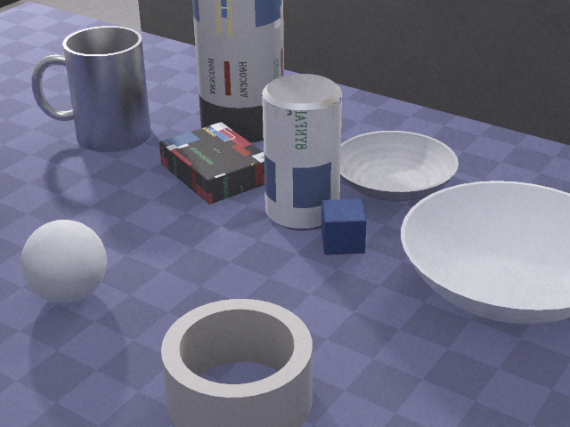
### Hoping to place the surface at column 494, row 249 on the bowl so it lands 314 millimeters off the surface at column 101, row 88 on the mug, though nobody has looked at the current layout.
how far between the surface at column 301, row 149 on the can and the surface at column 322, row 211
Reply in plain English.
56 millimeters or so.

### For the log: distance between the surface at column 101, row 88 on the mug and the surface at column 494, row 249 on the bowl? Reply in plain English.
Straight line: 400 millimeters.

